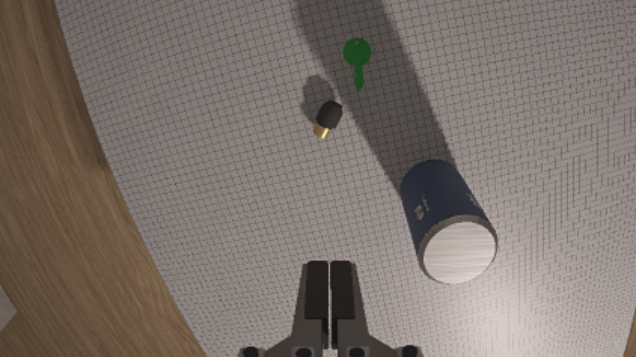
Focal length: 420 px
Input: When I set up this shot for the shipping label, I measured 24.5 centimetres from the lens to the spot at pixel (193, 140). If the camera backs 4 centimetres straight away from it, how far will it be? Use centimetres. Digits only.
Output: 28.5
